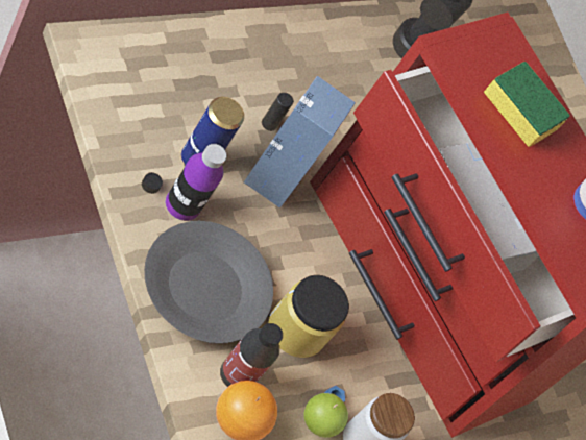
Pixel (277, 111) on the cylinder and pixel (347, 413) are 1.6ft apart.
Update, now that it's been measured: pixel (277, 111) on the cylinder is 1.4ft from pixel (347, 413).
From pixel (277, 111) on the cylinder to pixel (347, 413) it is 1.4ft.
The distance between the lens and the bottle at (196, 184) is 6.6ft.
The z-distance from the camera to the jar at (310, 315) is 6.5ft.
